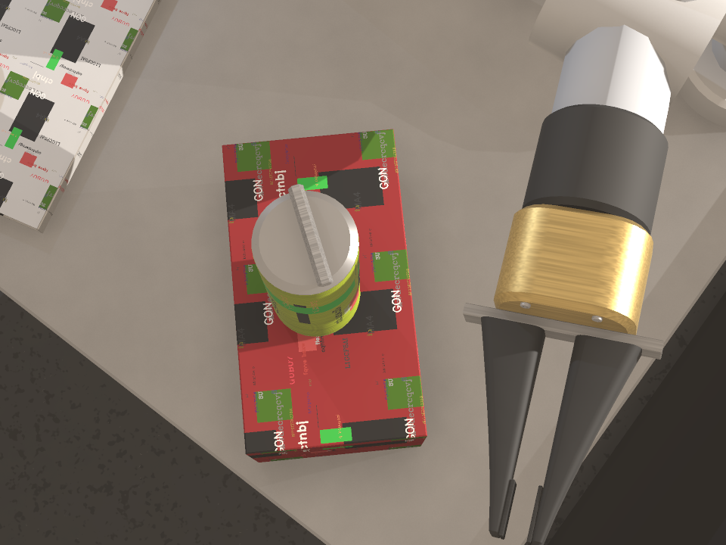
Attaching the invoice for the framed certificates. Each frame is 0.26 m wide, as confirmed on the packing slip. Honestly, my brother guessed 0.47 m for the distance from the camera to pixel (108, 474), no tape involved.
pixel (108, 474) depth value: 1.52 m
